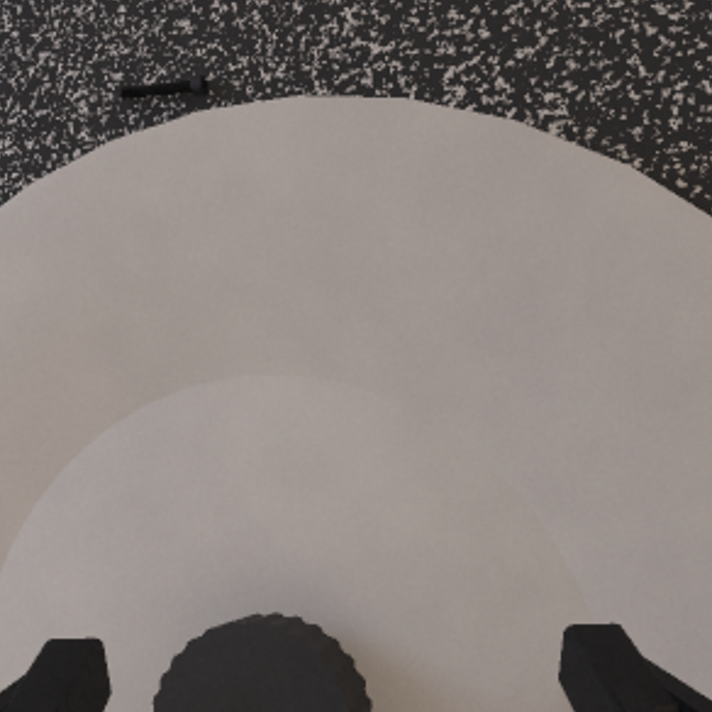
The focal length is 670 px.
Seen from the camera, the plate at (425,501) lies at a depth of 13.8 centimeters.
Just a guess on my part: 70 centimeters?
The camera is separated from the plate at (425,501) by 13.8 centimeters.
